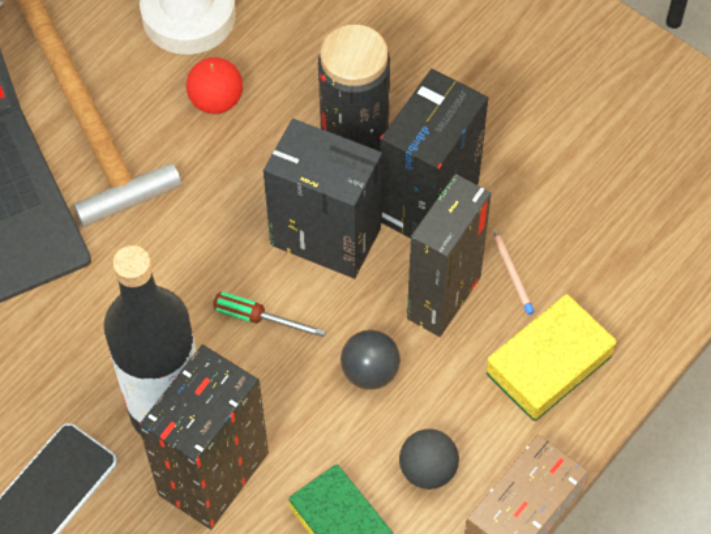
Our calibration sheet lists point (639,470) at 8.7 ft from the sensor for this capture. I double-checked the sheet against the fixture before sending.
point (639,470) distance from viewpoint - 8.7 ft.
